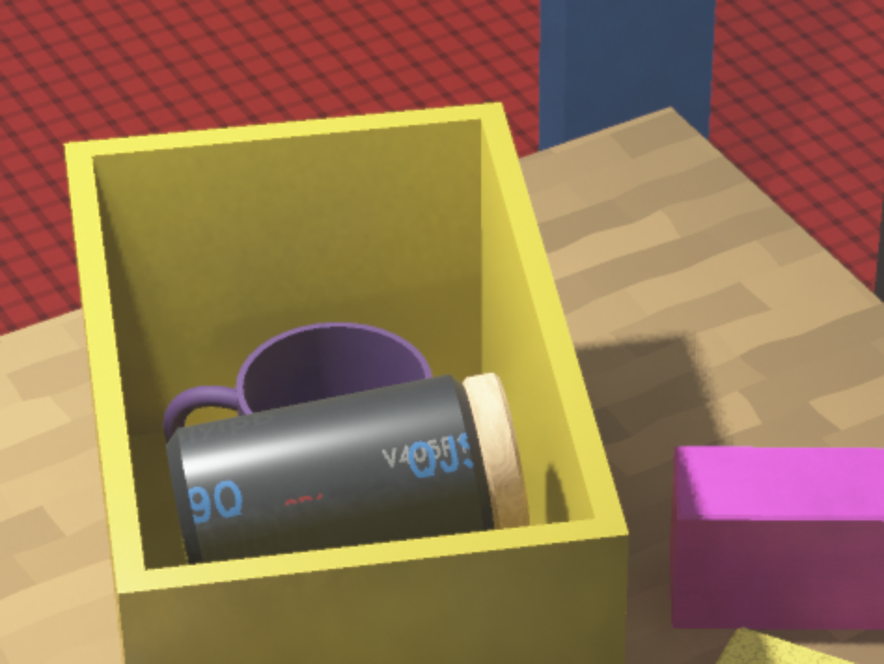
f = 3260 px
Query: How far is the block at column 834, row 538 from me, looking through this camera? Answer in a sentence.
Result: Measured from the camera, the block at column 834, row 538 is 4.7 feet away.
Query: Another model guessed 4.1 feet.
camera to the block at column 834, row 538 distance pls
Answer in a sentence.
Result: Seen from the camera, the block at column 834, row 538 lies at a depth of 4.7 feet.
